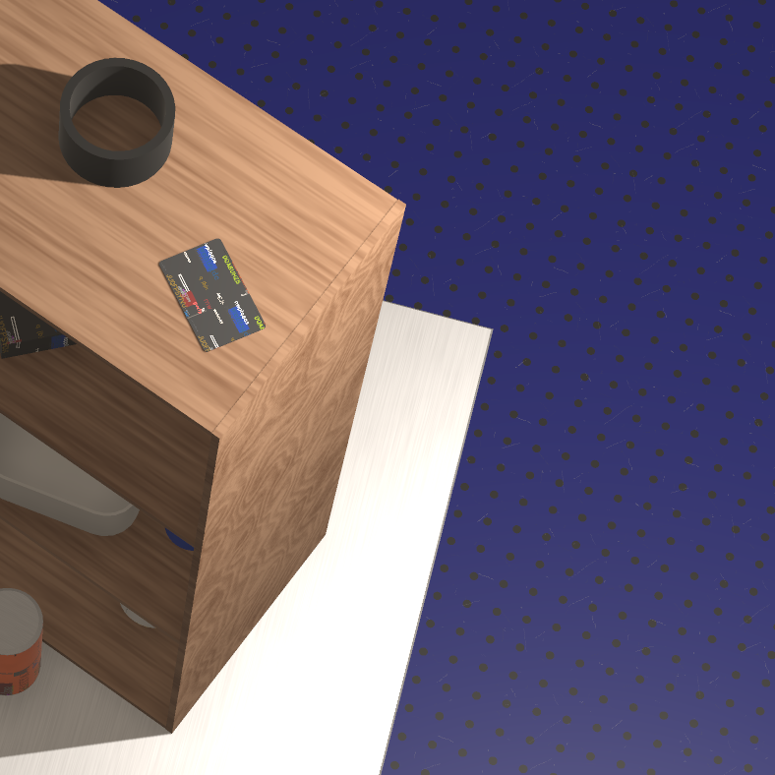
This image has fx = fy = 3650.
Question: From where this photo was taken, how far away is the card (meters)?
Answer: 2.87 m

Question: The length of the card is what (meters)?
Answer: 0.08 m

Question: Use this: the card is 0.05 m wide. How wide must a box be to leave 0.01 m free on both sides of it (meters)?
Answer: 0.07 m

